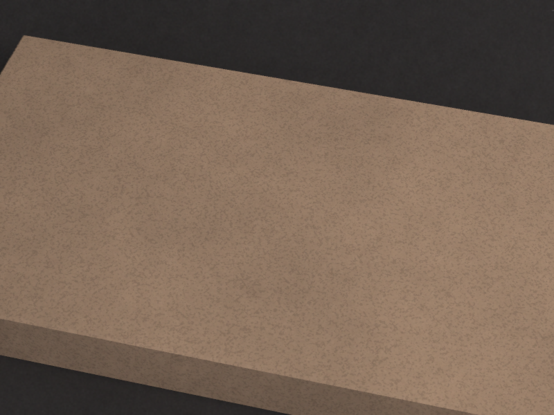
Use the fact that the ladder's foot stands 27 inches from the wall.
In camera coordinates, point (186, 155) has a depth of 19.5 inches.
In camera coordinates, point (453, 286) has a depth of 17.9 inches.
